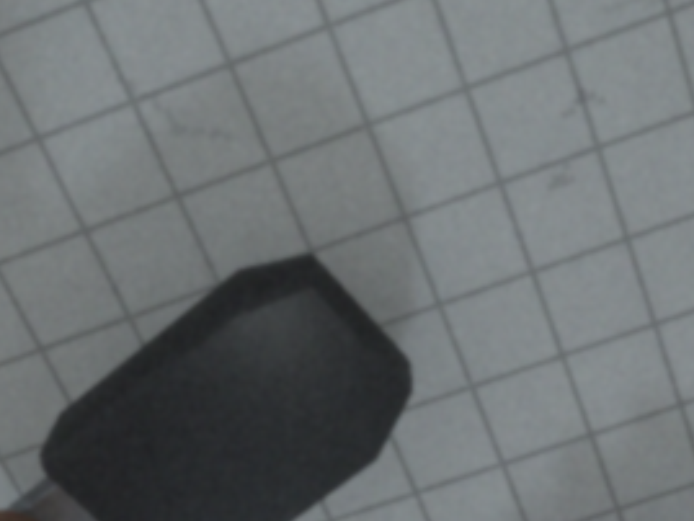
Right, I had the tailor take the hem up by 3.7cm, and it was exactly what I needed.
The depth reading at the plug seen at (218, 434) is 10.4cm.
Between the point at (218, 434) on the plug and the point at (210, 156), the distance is 2.3cm.
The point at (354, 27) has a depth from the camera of 10.2cm.
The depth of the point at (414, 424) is 11.4cm.
